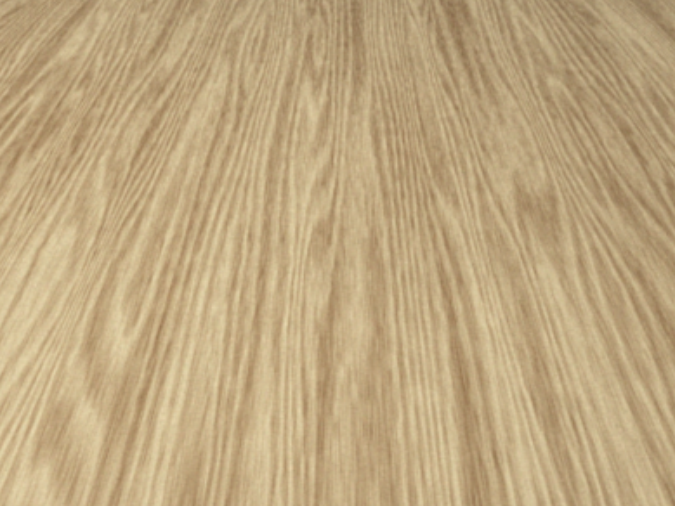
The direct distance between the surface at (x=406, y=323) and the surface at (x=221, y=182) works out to 138 millimeters.
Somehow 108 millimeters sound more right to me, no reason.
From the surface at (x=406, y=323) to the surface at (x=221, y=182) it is 138 millimeters.
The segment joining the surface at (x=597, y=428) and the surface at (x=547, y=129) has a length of 242 millimeters.
